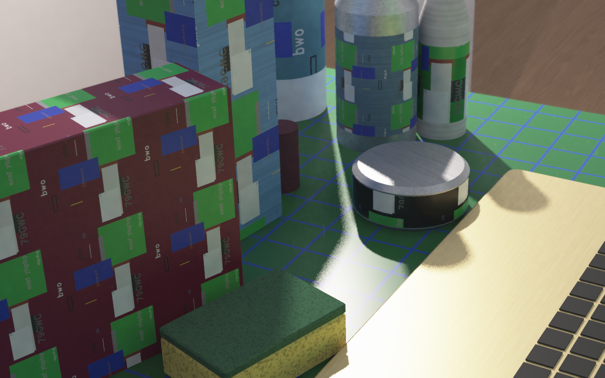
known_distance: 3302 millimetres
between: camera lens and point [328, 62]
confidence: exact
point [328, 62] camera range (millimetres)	3302
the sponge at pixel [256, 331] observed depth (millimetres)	583
